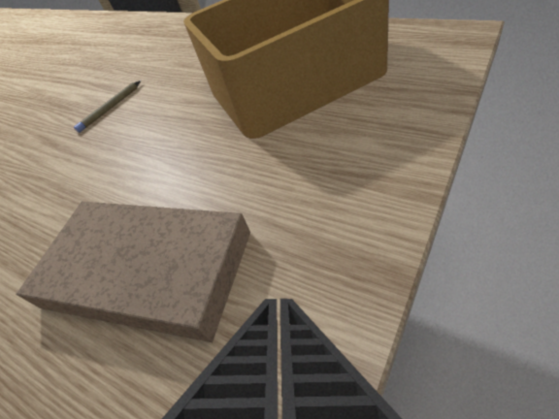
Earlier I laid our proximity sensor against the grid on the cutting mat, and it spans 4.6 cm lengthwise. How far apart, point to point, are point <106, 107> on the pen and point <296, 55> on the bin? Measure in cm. 23.2 cm.
